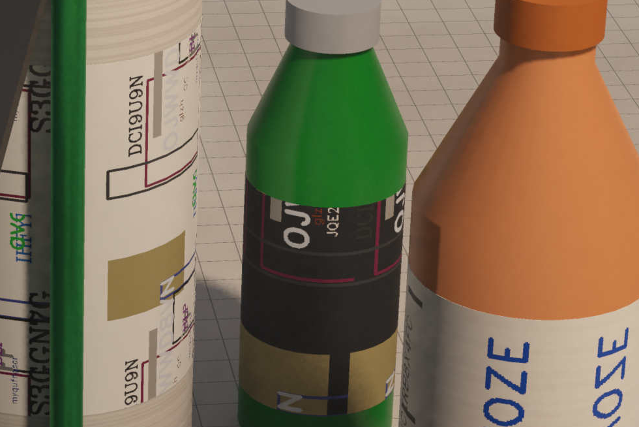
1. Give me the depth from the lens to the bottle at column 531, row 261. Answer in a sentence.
The range from the camera to the bottle at column 531, row 261 is 81.2 centimeters.
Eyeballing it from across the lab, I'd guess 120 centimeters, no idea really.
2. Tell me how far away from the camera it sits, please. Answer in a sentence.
Relative to the camera, the bottle at column 531, row 261 sits at a depth of 81.2 centimeters.
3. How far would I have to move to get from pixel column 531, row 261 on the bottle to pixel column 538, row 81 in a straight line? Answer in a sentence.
The Euclidean distance from pixel column 531, row 261 on the bottle to pixel column 538, row 81 measures 4.8 centimeters.
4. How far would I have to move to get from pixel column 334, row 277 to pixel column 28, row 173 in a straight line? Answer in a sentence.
The Euclidean distance from pixel column 334, row 277 to pixel column 28, row 173 measures 12 centimeters.
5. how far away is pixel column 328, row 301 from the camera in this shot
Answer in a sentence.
The z-distance from the camera to pixel column 328, row 301 is 97.3 centimeters.
